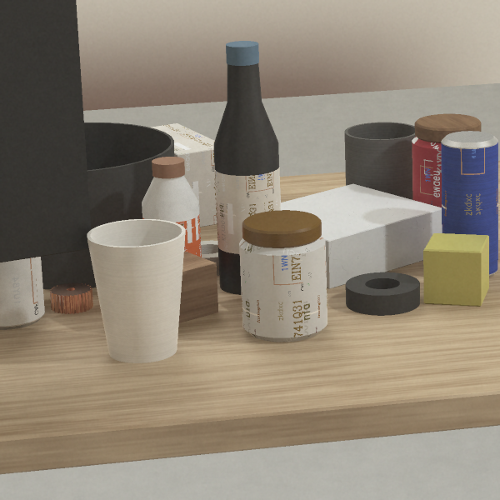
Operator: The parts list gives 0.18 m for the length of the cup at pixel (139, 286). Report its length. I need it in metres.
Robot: 0.18 m
